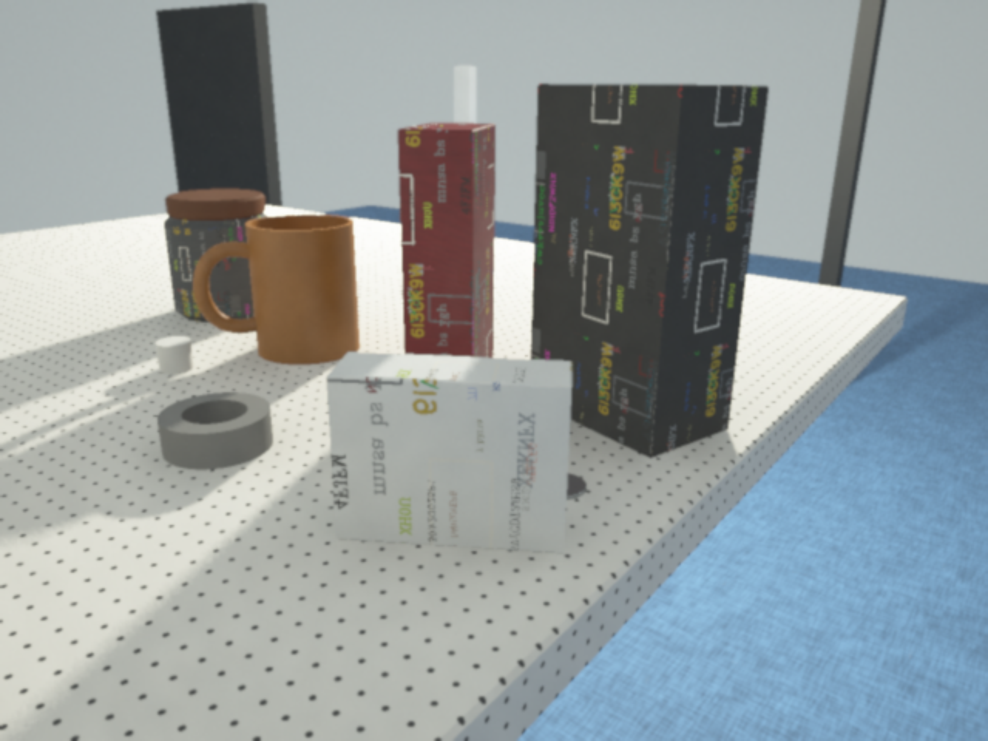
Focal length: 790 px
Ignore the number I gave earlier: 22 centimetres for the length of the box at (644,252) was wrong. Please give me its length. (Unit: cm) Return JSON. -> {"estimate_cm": 17.6}
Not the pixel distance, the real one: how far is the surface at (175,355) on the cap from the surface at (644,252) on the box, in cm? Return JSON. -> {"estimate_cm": 30.7}
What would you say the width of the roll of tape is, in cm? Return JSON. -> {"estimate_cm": 5.2}
